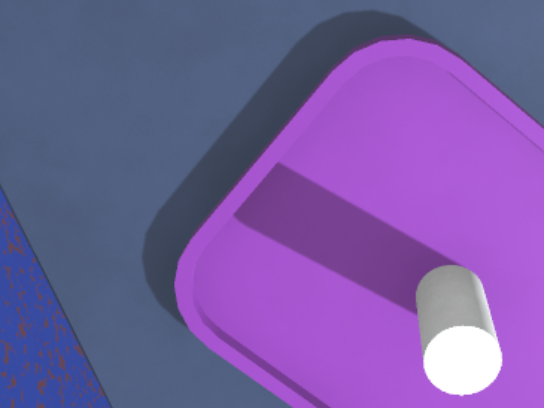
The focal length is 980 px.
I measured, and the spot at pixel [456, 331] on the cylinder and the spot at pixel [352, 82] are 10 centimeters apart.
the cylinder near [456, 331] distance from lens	34.1 centimeters
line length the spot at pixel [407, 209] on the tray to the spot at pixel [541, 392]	10.1 centimeters
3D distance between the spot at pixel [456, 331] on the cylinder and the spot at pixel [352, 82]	10 centimeters
